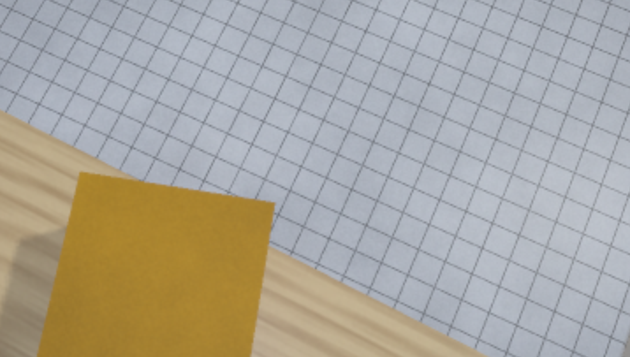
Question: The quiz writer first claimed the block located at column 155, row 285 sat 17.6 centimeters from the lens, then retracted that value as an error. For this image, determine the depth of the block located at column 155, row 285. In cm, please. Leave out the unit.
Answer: 14.8

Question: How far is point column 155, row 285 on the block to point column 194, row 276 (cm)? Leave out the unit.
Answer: 1

